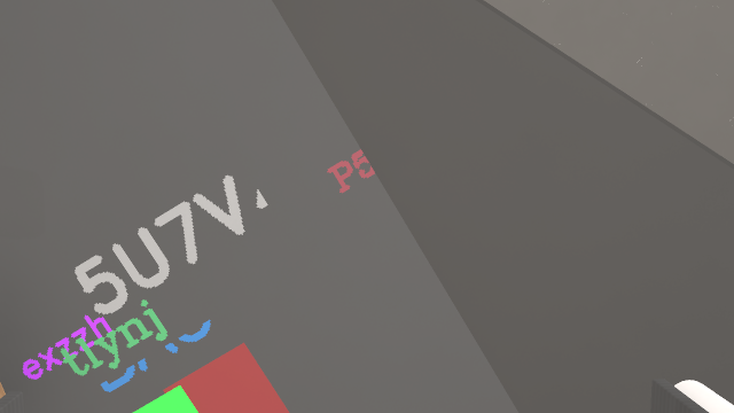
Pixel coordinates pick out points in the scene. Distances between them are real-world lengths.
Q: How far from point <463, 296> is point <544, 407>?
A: 5.3 cm
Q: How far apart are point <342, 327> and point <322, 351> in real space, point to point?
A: 1.2 cm
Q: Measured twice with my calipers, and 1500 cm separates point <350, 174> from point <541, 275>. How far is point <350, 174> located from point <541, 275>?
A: I think there's been a mix-up: it looks like 7.9 cm, not 1500 cm.
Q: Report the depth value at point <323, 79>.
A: 21.4 cm
